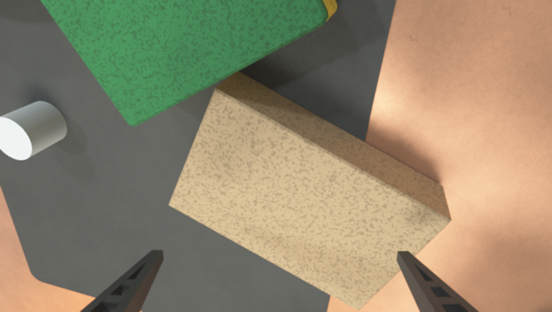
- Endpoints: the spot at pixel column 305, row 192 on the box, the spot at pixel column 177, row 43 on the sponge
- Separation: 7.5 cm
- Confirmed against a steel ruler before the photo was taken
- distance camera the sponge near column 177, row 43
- 12.8 cm
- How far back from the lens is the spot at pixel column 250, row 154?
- 14.9 cm
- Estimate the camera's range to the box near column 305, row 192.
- 15.1 cm
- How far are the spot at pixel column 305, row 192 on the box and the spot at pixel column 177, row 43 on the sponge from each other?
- 7.5 cm
